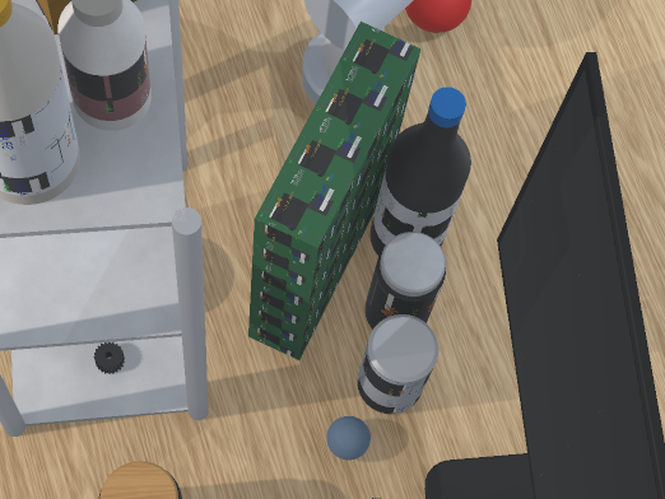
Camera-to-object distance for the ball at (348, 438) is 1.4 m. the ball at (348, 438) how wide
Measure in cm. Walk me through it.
Depth ≈ 140.0 cm (given)
Edge pixels: (326, 437), (370, 437)
Size in the image = 370 - 326 = 44 px
Focal length ≈ 1460 px
Physical size = depth · size in the image / focal length = 140.0 · 44 / 1460 = 4.2 cm
